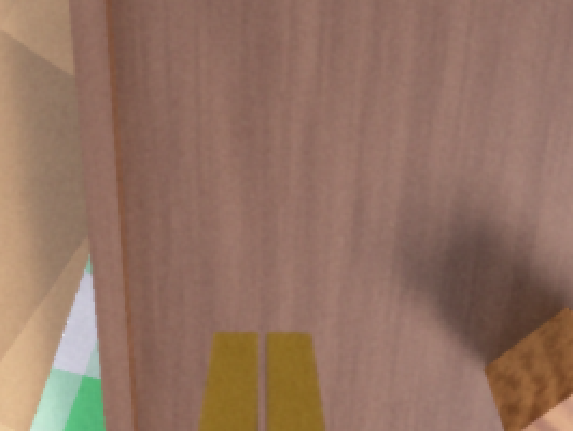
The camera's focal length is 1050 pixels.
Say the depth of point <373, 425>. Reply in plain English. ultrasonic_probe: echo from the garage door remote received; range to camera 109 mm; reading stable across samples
It's about 265 mm away.
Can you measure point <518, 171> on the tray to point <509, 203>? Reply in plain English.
Estimated: 8 mm.
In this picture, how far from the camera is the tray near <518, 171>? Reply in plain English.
229 mm, roughly.
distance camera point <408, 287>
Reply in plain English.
The camera is 244 mm from point <408, 287>.
